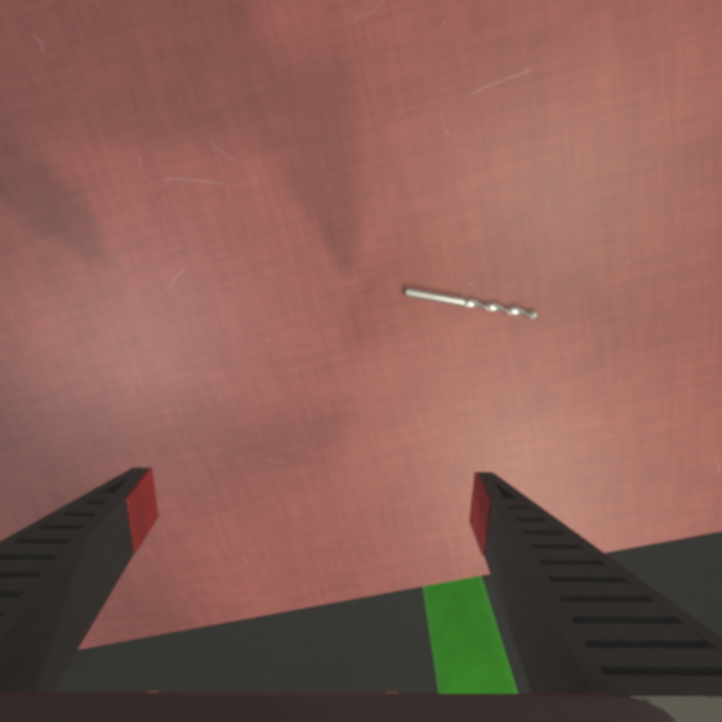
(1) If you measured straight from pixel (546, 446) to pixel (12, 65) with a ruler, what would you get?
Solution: 0.294 m
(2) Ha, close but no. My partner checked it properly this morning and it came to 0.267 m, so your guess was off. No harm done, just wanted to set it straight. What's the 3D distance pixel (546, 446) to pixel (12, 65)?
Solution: 0.267 m
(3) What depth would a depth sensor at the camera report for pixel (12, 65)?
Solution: 0.172 m
